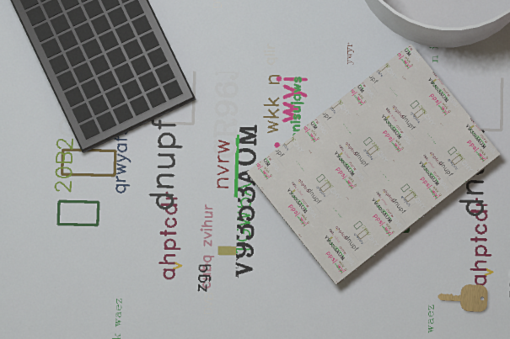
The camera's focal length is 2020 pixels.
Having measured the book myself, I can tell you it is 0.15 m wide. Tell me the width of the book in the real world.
0.15 m
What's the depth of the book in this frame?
2.11 m
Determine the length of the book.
0.22 m
